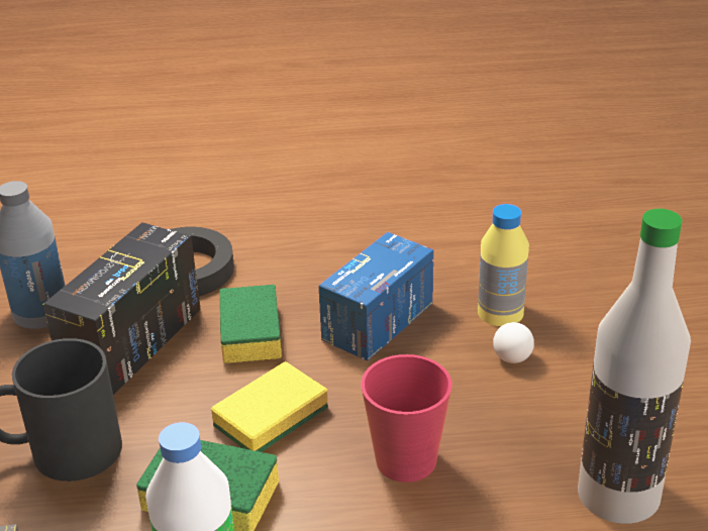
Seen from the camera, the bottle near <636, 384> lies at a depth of 92.7 cm.
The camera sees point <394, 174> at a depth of 153.6 cm.
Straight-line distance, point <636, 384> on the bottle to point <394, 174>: 67.1 cm.
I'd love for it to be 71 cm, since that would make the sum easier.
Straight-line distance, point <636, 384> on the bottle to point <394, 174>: 67.1 cm.
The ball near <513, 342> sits 118 cm from the camera.
